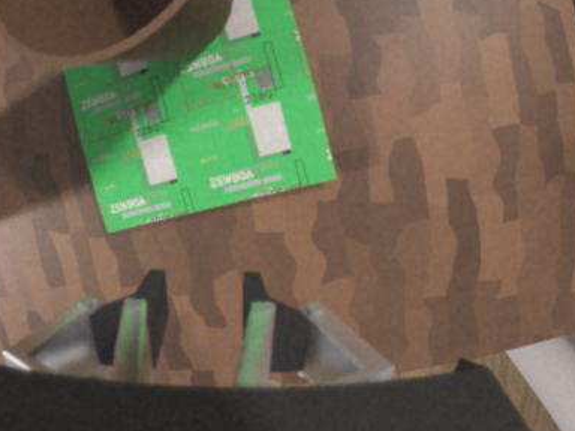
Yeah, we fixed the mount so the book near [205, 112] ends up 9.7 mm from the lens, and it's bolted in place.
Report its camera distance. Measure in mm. It looks closer to 183 mm, so I'd double-check that 9.7 mm.
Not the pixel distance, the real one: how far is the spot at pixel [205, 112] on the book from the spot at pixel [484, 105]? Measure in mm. 142 mm
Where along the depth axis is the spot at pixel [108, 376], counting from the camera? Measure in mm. 236 mm
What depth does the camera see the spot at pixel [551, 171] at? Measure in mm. 190 mm
